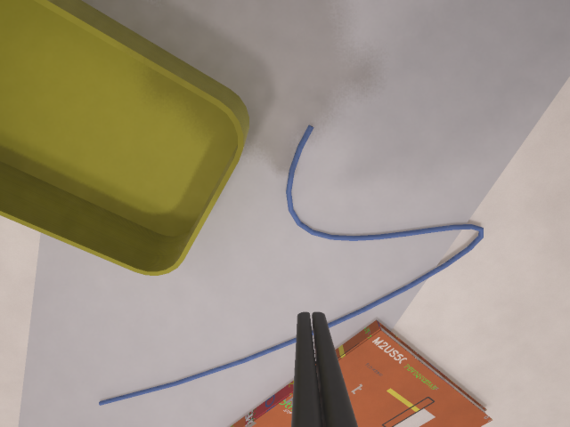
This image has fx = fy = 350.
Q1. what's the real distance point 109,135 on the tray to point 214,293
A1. approx. 12.6 centimetres

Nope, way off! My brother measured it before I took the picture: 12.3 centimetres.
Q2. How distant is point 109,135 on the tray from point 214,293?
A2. 12.3 centimetres

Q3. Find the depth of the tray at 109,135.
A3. approx. 19.5 centimetres

